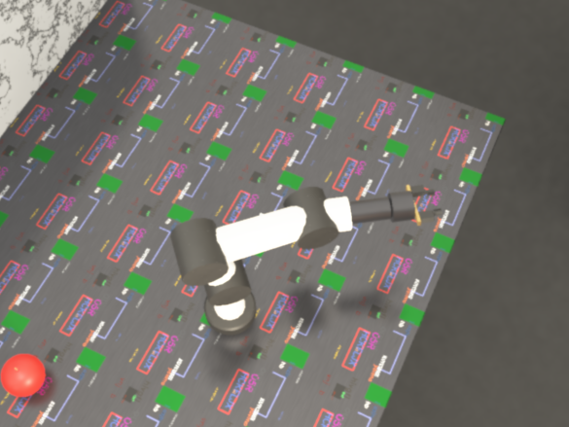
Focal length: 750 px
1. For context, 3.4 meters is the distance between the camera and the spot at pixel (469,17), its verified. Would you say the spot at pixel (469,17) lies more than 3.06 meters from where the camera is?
Yep
